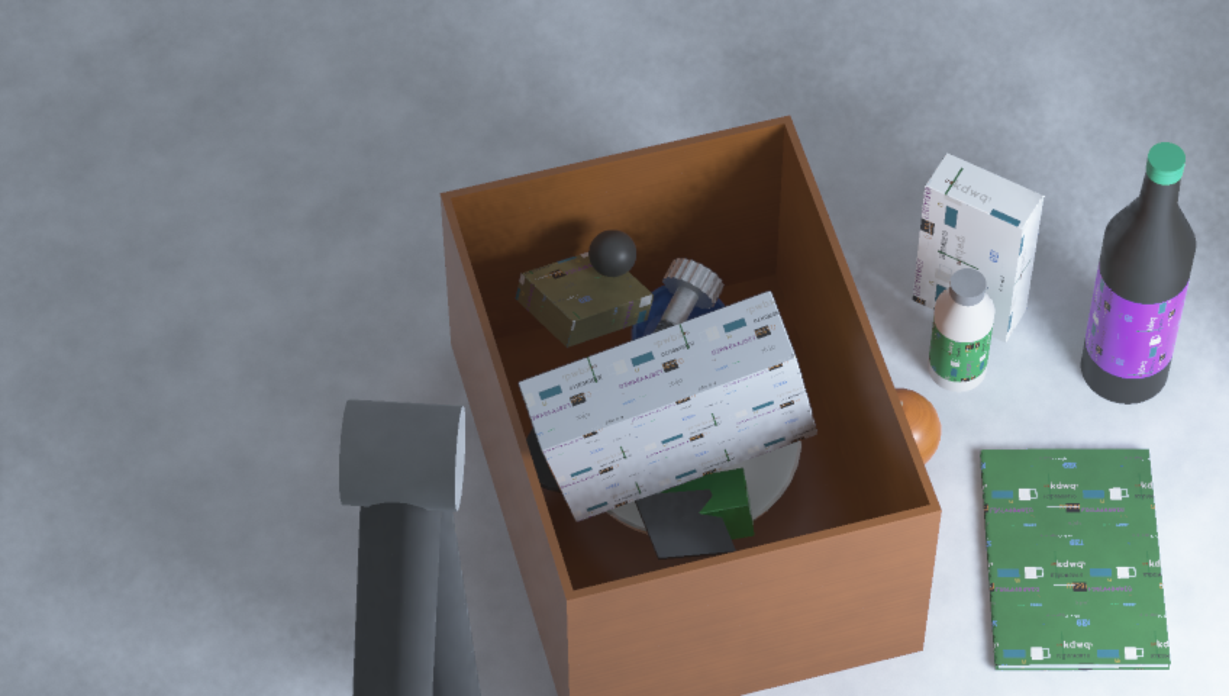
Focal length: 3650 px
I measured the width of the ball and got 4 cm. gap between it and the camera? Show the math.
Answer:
True span = 4.0 cm (your figure)
Opposite edges: (589, 253), (635, 253)
Span in the image = 635 − 589 = 46 px
Depth = focal length × true span / span in the image = 3650 × 4.0 / 46 = 317.4 cm
